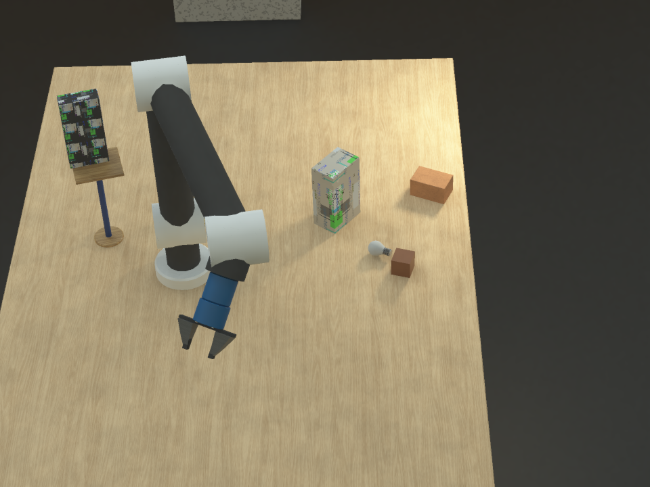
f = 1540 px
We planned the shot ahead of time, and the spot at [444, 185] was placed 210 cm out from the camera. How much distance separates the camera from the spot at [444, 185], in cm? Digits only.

210

